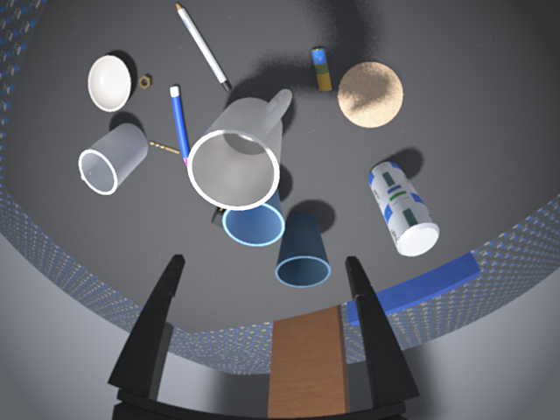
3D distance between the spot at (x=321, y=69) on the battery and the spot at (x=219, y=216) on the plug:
25 centimeters.
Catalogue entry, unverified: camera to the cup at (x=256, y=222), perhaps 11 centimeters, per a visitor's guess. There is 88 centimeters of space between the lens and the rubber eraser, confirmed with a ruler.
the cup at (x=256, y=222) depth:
33 centimeters.
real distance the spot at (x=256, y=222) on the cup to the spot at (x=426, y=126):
28 centimeters.
